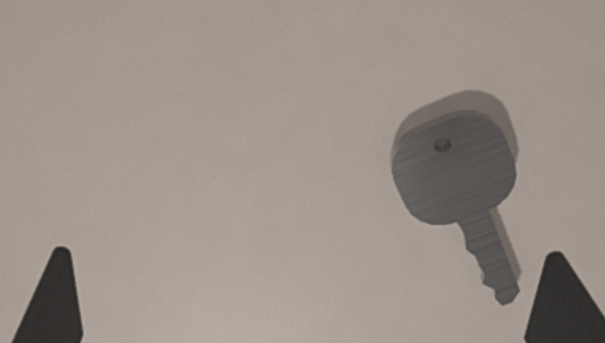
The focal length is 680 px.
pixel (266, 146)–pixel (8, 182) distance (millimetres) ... 65
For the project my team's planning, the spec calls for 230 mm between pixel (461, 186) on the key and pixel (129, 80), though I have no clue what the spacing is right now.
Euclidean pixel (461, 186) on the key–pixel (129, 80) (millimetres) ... 82
